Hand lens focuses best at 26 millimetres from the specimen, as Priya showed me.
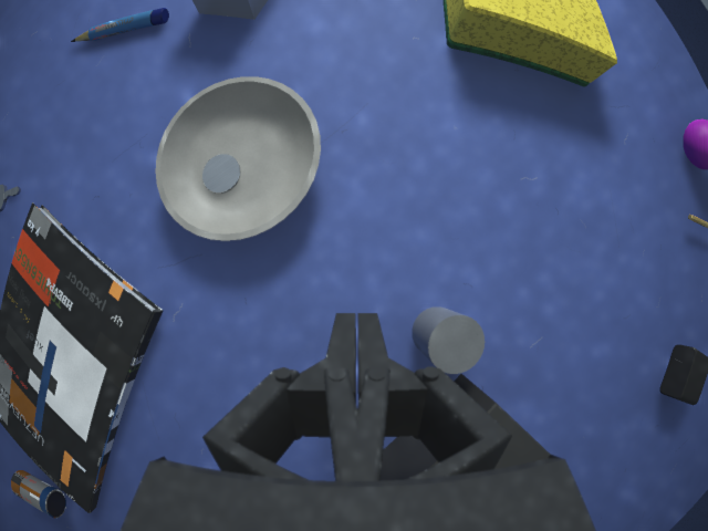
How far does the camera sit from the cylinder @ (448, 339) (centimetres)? About 12.9 centimetres.
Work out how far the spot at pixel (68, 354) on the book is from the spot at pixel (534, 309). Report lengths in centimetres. About 27.2 centimetres.
